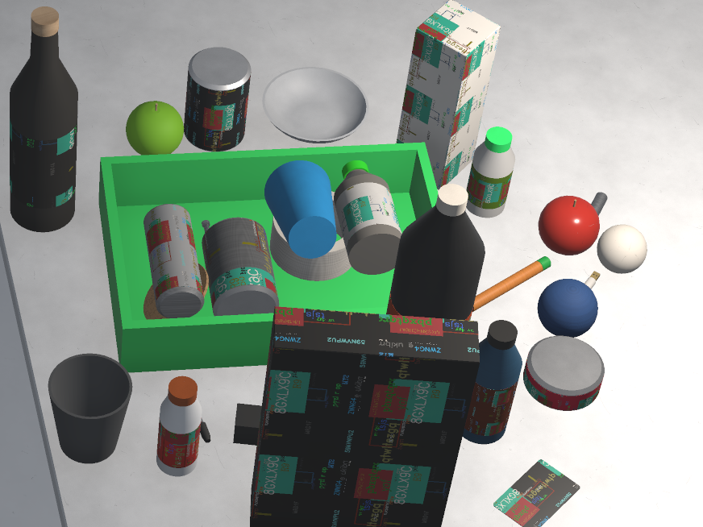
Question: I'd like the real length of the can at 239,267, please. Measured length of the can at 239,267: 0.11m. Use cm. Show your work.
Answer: True size = 11.0 cm, as given
There's nothing to calculate: the length is 11.0 cm.
